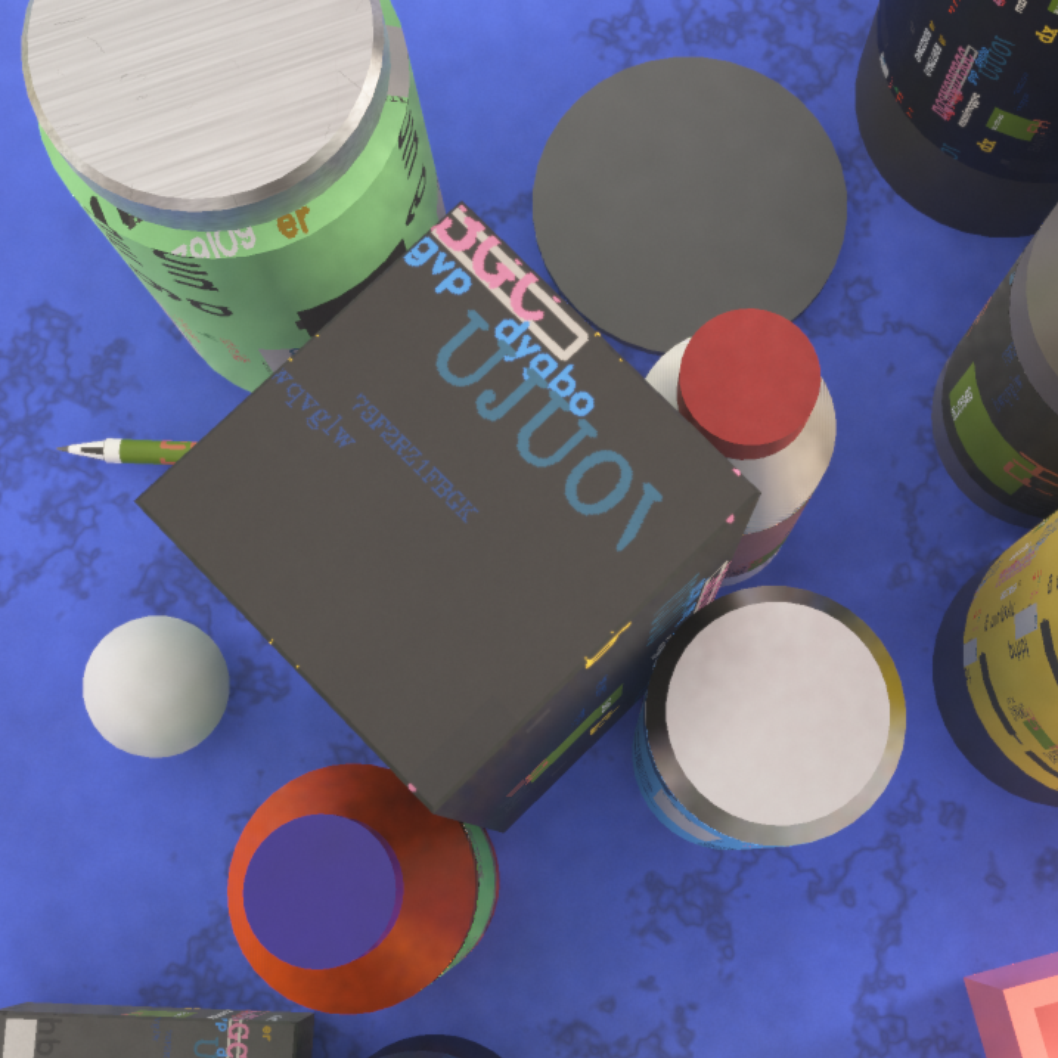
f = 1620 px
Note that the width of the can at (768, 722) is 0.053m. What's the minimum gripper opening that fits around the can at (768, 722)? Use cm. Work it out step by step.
Actual span = 5.3 cm (your figure)
No estimate is needed, so the answer is 5.3 cm.
